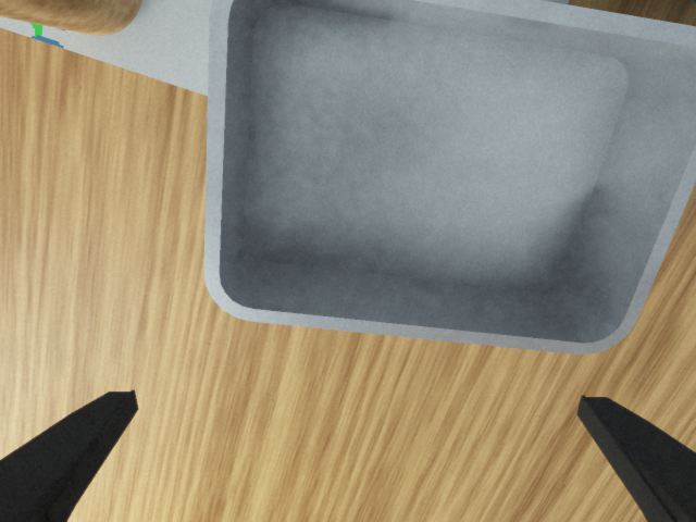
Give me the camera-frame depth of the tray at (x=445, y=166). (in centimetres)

15.5 cm

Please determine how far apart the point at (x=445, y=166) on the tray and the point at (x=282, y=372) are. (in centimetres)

10.7 cm

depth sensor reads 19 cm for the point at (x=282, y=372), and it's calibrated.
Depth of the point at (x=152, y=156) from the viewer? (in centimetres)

15.5 cm

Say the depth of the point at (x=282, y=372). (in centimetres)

19 cm

